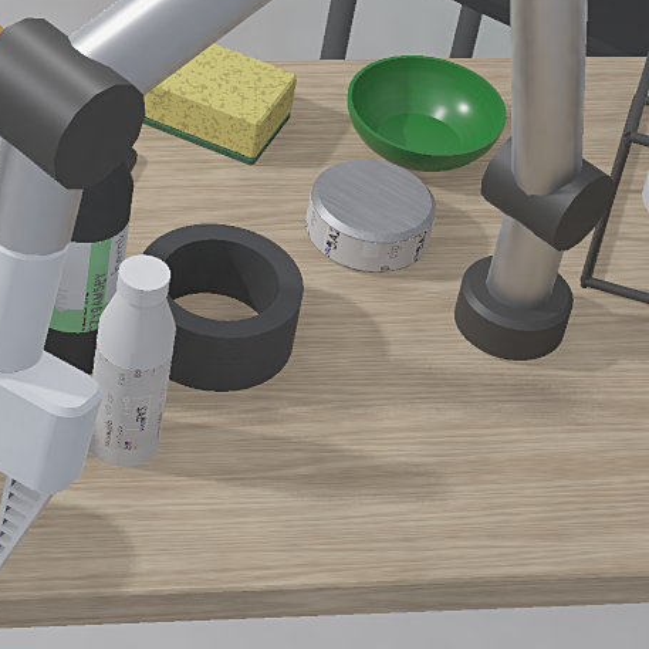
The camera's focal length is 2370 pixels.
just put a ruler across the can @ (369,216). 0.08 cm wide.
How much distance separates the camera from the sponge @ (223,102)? 1.65 m
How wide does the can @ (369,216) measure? It looks closer to 0.08 m, so I'd double-check that 0.08 cm.
